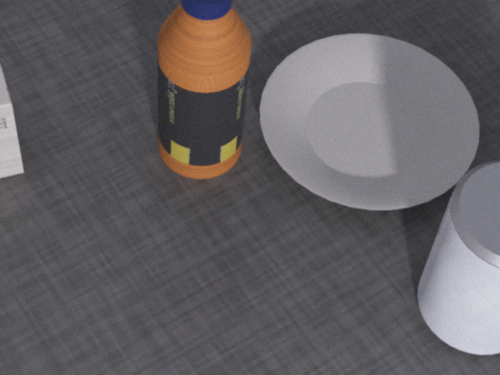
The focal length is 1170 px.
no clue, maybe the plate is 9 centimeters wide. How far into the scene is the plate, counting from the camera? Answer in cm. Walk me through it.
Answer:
Physical span ≈ 14.8 cm
Endpoints: (263, 91), (475, 152)
Span in pixels = √((475 − 263)² + (152 − 91)²) = 221 px
Distance = focal length × physical span / span in pixels = 1170 × 14.8 / 221 = 78.4 cm
